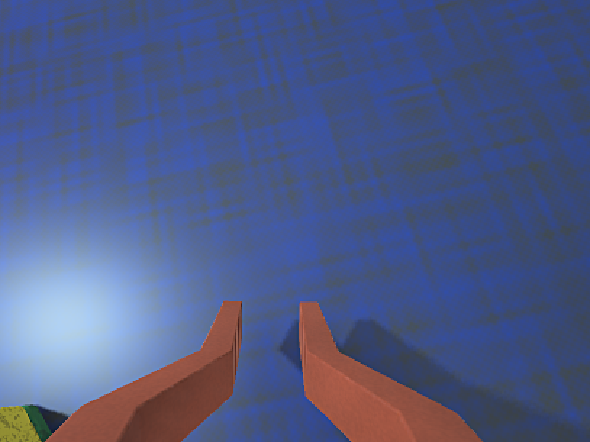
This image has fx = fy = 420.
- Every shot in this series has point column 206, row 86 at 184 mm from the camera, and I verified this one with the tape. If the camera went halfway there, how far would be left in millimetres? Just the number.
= 92
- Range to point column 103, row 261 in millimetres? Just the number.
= 159
